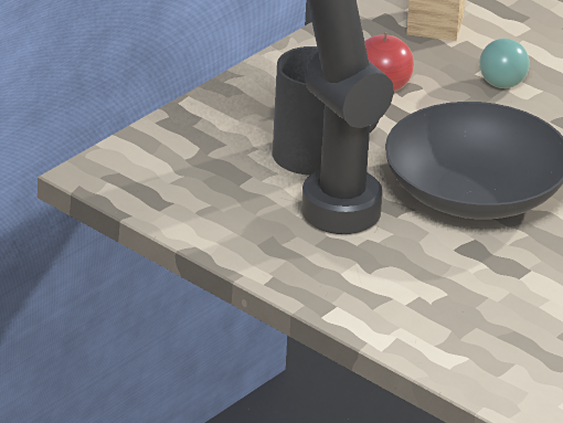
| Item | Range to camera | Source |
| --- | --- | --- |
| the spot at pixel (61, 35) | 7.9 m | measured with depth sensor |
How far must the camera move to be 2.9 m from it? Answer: 5 m.
